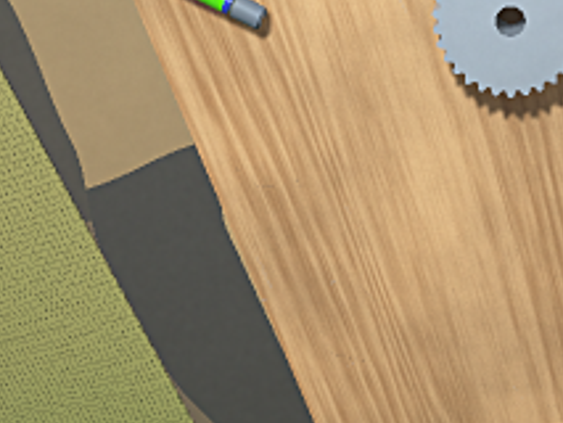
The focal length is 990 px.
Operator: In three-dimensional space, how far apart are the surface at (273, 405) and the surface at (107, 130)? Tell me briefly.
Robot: Somewhere around 13.1 centimeters.
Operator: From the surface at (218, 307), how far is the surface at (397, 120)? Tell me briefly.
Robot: ~11.1 centimeters
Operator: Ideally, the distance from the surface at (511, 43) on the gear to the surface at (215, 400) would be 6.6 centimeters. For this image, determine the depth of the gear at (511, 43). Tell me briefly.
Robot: Roughly 31.9 centimeters.
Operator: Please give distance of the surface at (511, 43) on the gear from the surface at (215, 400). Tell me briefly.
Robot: Close to 20.2 centimeters.
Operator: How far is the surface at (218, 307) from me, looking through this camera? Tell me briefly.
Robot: The surface at (218, 307) sits about 40.9 centimeters away.
